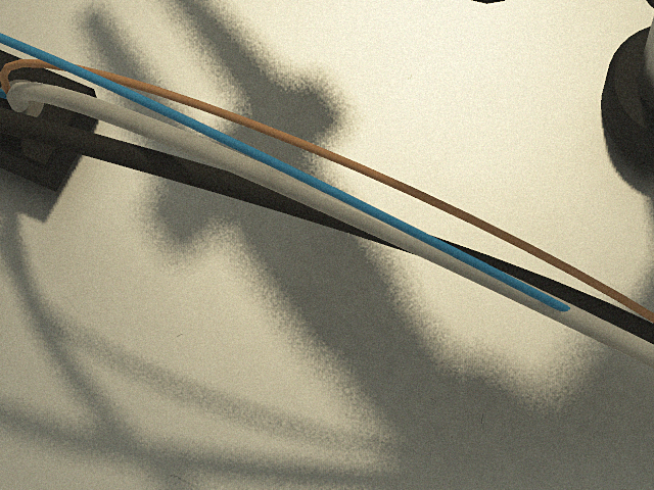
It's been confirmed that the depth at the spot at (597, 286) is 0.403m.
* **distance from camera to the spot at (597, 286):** 0.403m
